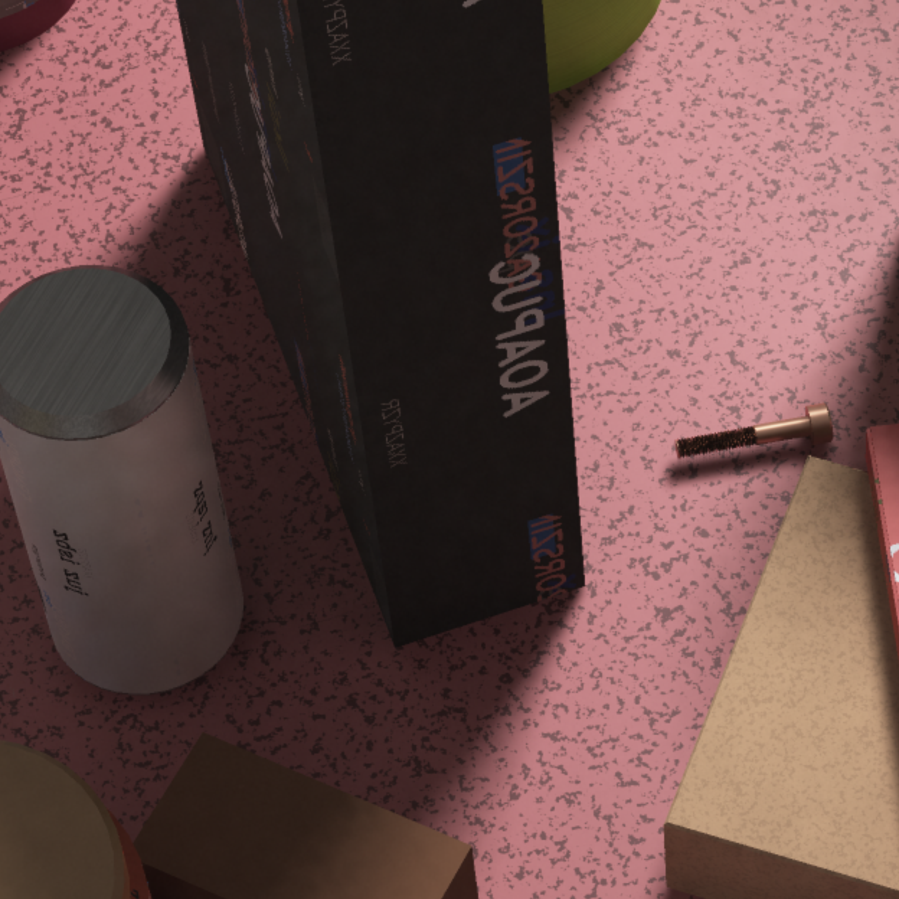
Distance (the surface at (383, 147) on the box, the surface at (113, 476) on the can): 132 millimetres
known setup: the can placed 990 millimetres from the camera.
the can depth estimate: 990 millimetres
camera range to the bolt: 1123 millimetres
